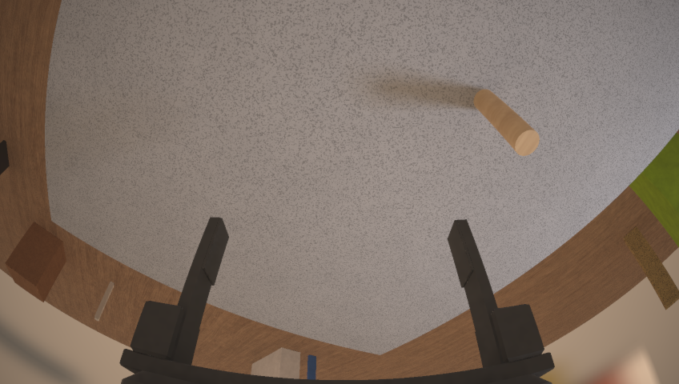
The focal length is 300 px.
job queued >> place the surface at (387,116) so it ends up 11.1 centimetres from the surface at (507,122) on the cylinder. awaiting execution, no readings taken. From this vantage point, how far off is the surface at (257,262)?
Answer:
31.5 centimetres
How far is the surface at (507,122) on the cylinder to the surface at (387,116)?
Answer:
8.5 centimetres
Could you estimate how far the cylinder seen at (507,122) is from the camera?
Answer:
16 centimetres
